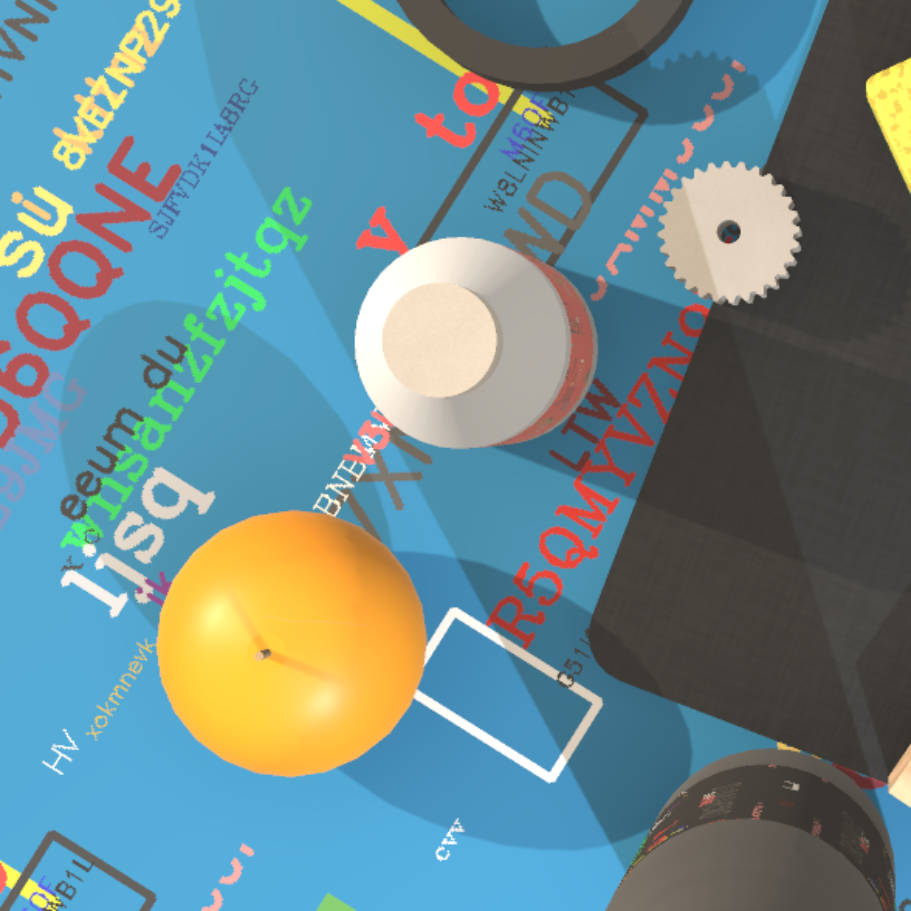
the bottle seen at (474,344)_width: 56mm
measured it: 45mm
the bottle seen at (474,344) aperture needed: 45mm
